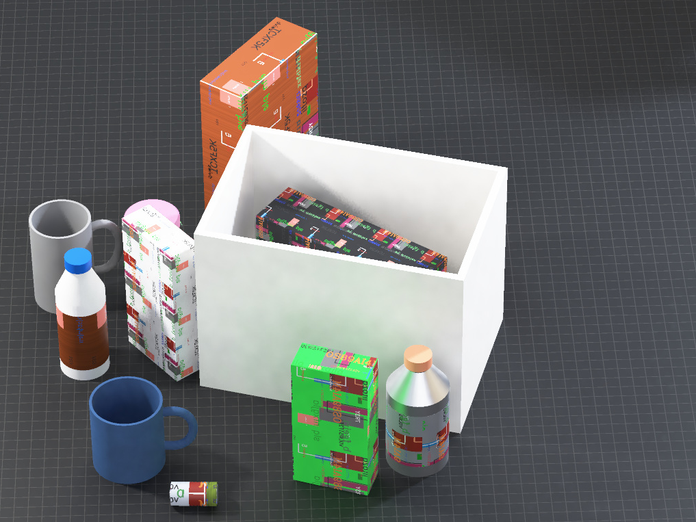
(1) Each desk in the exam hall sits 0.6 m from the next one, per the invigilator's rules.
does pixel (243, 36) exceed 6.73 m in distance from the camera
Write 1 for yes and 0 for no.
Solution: 0
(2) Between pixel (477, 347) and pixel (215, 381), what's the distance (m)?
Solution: 0.3 m.
